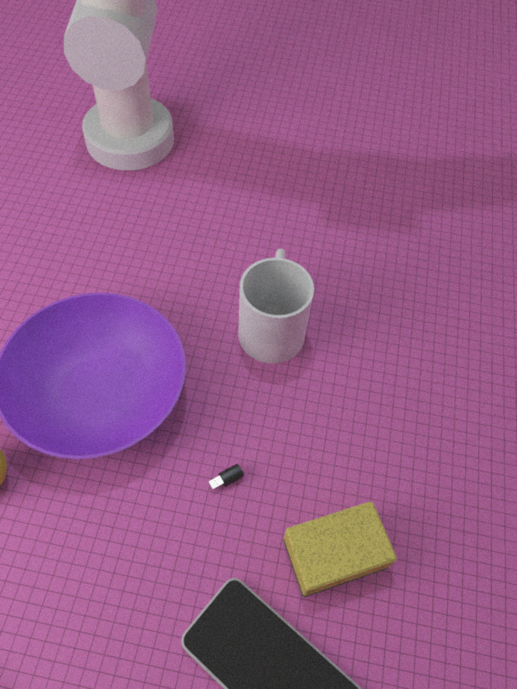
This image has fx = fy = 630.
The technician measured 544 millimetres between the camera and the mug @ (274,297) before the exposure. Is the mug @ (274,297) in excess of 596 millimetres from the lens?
No.
